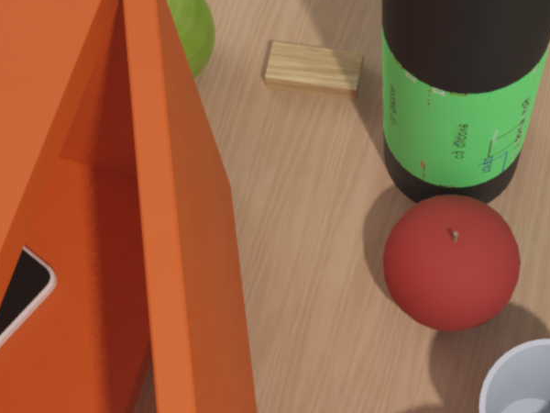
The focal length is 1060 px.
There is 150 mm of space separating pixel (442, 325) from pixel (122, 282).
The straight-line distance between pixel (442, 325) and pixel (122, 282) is 150 mm.
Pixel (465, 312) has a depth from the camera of 446 mm.
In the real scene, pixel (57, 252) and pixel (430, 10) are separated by 232 mm, point to point.
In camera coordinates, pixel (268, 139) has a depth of 534 mm.
